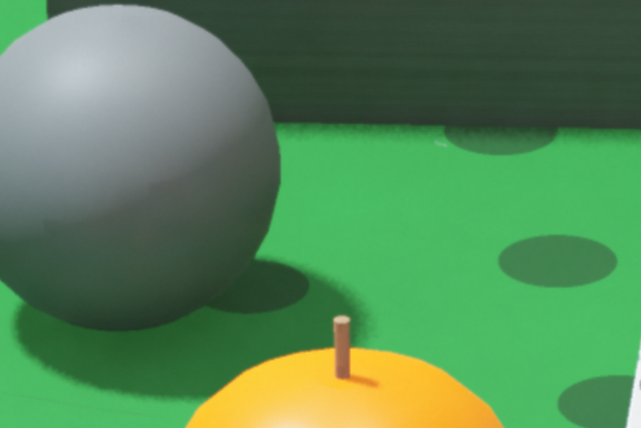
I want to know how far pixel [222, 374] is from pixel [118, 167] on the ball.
4.6 cm
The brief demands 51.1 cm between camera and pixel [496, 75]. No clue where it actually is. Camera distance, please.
114.3 cm
